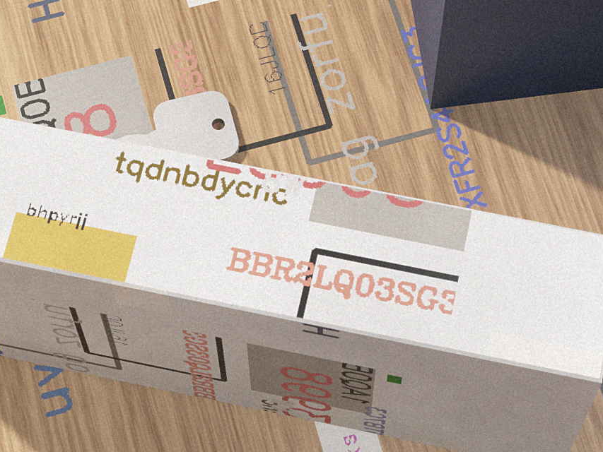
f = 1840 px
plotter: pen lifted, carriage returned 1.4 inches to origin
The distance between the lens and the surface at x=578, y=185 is 22 inches.
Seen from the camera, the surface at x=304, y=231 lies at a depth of 18 inches.
